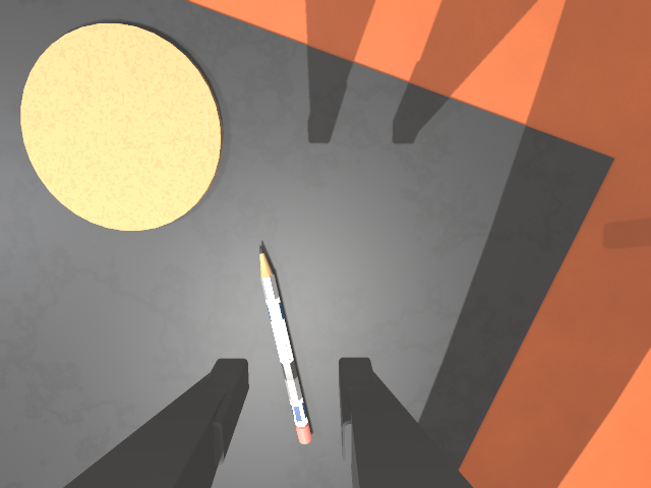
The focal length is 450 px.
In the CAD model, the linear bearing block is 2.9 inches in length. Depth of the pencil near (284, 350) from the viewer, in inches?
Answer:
about 9.7 inches
